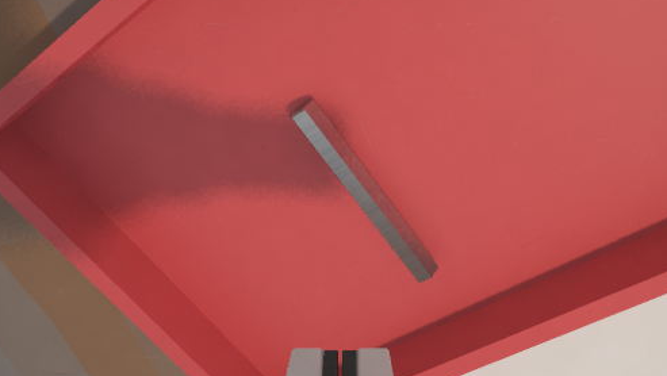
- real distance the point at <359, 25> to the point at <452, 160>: 1.8 inches.
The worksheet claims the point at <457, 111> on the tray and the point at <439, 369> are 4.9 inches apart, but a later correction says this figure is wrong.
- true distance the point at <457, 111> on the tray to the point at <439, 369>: 3.1 inches.
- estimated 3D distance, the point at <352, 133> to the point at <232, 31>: 1.7 inches.
